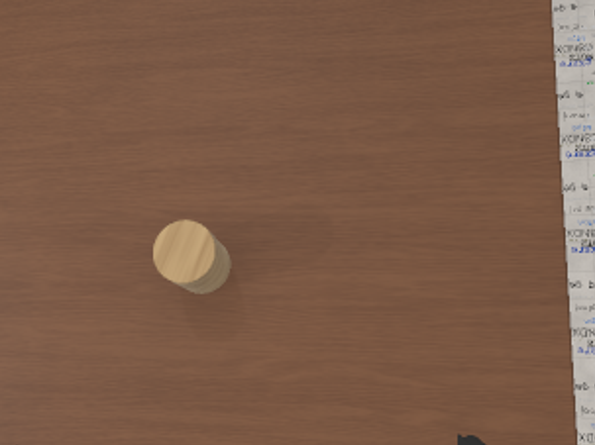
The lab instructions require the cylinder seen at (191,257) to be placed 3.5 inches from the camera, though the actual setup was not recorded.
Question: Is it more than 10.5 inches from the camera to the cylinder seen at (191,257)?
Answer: yes

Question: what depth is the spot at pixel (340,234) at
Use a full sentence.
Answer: The distance from the camera to the spot at pixel (340,234) is 18.5 inches.

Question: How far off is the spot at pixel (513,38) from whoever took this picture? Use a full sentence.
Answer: Measured from the camera, the spot at pixel (513,38) is 19.4 inches away.

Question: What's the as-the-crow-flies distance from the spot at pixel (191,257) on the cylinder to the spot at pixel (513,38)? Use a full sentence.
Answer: Going straight from the spot at pixel (191,257) on the cylinder to the spot at pixel (513,38) covers 11.1 inches.

